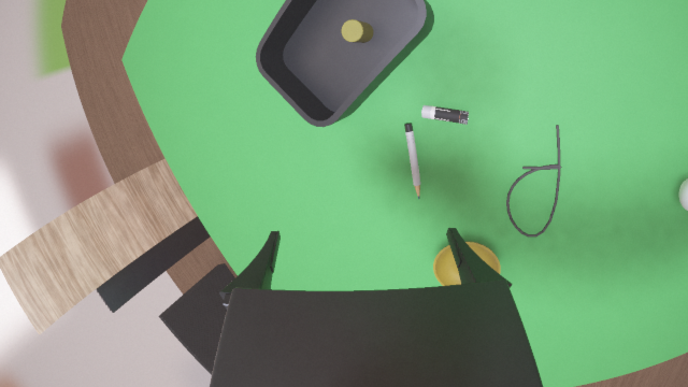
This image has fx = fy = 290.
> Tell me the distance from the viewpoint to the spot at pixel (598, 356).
12.3 in
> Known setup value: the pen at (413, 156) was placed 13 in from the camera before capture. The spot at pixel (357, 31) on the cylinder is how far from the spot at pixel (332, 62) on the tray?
2.7 in
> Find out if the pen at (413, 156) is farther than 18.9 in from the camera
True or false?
False
